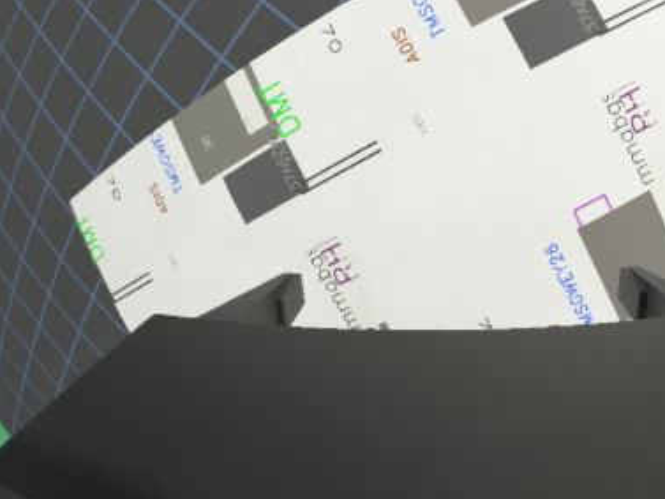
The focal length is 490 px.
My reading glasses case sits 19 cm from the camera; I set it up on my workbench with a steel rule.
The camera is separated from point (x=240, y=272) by 19 cm.
